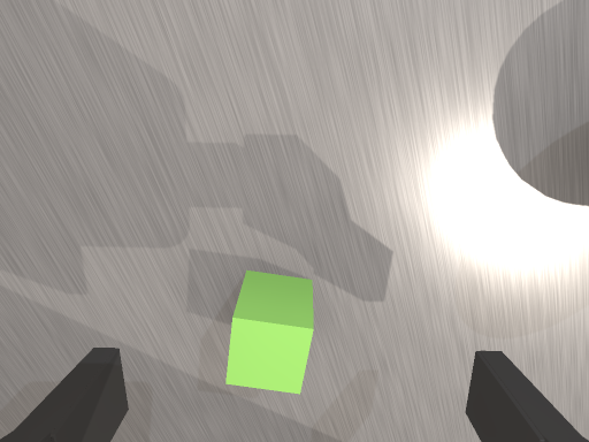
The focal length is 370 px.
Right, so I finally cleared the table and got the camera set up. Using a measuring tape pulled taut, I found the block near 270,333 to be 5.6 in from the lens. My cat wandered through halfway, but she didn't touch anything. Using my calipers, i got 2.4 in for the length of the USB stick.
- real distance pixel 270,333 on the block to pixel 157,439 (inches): 5.3
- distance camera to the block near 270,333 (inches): 5.6
